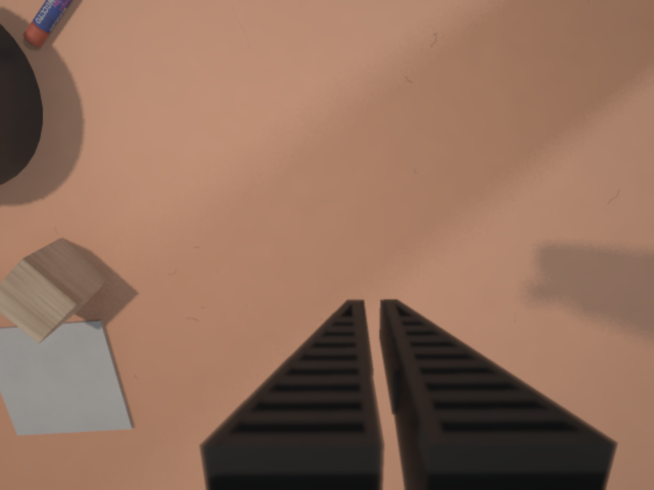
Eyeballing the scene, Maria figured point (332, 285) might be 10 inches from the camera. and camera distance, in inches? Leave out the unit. 11.7
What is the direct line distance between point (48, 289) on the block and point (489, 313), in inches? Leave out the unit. 10.3
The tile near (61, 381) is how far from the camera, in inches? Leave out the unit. 12.9
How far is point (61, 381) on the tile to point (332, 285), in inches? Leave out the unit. 7.9
